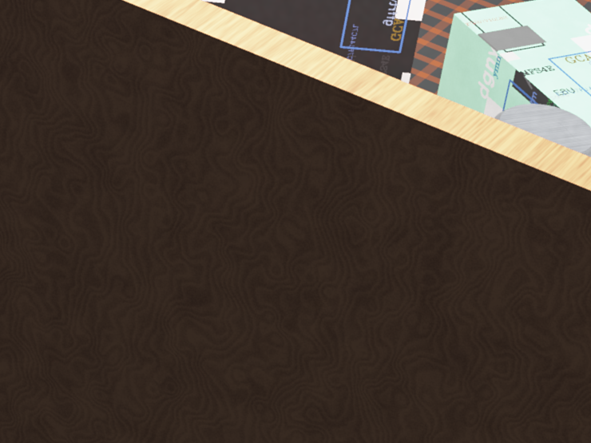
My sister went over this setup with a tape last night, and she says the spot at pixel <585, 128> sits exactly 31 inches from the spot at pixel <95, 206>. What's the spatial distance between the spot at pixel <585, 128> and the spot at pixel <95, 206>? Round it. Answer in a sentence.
It comes to 31 inches.
